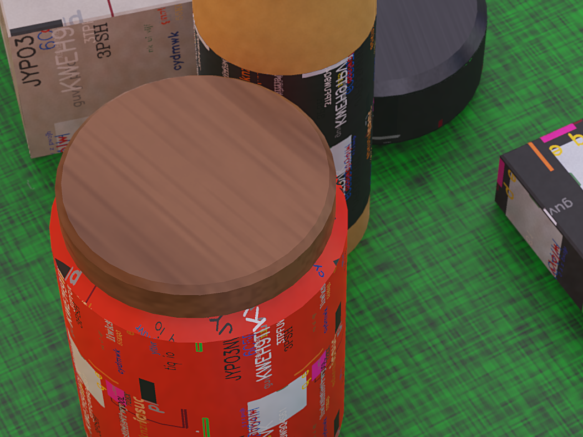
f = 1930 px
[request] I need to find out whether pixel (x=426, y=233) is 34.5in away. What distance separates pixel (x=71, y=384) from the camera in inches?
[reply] 25.8
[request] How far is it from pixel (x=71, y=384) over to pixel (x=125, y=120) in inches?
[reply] 5.1
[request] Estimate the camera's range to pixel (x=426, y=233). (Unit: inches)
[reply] 27.2
